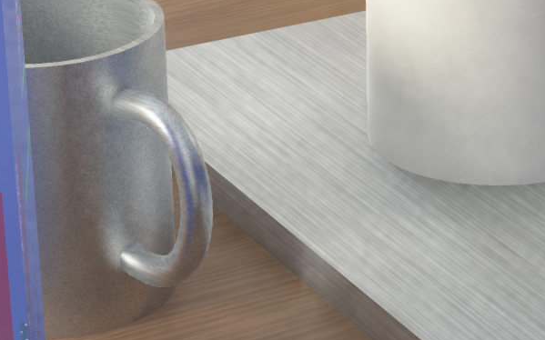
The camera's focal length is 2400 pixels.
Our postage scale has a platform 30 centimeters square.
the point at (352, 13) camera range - 102.7 centimeters
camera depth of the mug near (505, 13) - 79.7 centimeters
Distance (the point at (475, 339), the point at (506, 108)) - 11.7 centimeters
